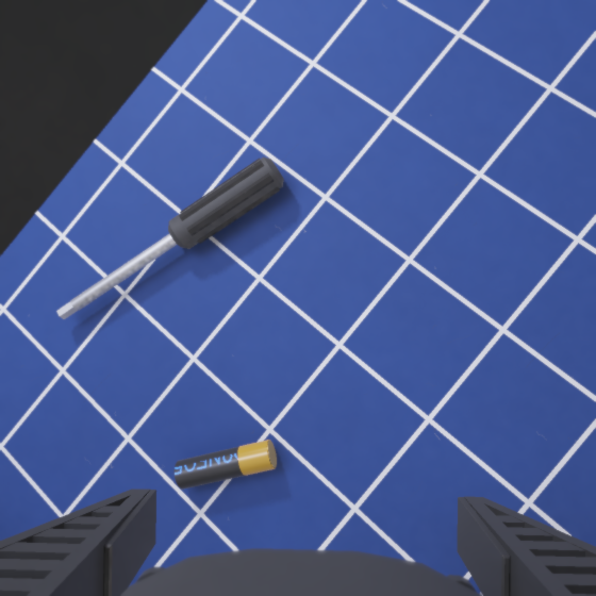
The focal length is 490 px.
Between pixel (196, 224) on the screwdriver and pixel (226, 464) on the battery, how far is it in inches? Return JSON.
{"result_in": 4.8}
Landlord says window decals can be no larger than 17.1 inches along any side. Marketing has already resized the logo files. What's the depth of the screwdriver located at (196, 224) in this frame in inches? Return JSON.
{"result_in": 10.2}
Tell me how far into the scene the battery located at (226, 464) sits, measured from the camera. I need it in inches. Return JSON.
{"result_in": 9.5}
